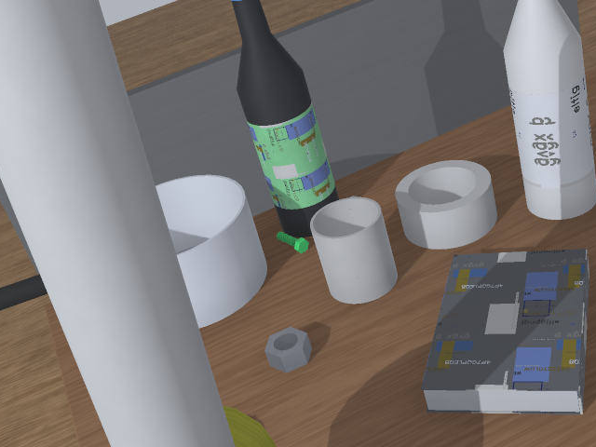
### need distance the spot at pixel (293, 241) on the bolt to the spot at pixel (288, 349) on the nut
around 20.1 cm

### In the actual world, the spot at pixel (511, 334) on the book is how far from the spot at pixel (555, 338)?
around 3.8 cm

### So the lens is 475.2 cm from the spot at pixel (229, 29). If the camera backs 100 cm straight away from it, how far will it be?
575.2 cm

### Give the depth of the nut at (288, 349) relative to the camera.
around 90.4 cm

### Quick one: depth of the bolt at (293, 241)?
around 108.5 cm

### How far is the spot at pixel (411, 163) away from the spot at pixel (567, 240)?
around 28.3 cm

